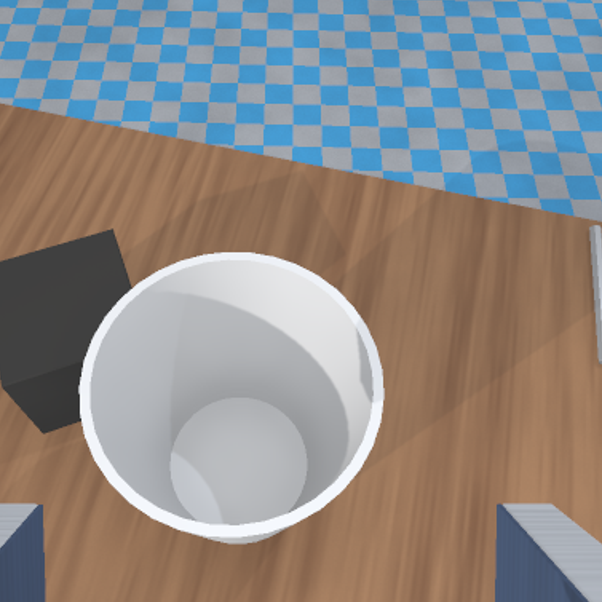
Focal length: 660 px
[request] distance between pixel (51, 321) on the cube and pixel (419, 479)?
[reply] ~15.6 centimeters
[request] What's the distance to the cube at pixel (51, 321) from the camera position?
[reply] ~23.4 centimeters
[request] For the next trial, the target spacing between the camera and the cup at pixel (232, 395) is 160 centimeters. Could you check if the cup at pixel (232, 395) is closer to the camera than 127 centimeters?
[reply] yes
